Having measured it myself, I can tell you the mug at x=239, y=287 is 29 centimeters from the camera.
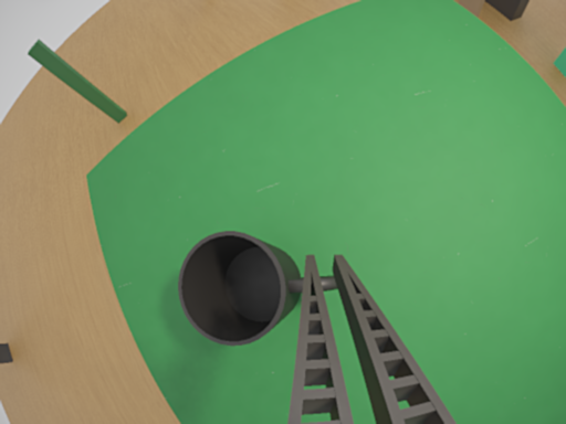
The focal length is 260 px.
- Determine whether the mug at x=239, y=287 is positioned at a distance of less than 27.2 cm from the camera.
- no
